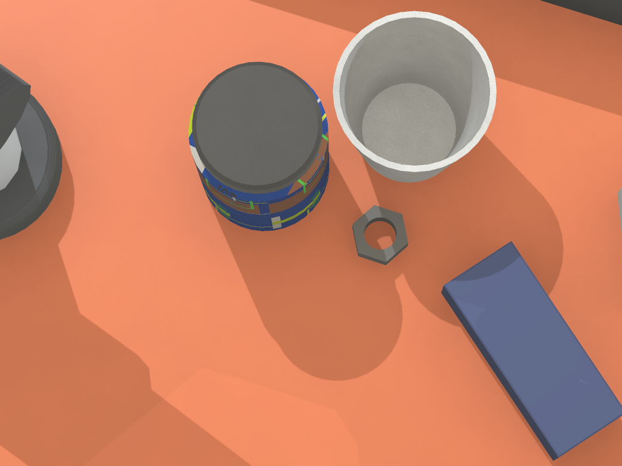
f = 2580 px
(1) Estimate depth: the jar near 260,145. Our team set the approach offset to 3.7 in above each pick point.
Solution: roughly 46.7 in
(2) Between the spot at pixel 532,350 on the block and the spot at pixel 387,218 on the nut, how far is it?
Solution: roughly 4 in
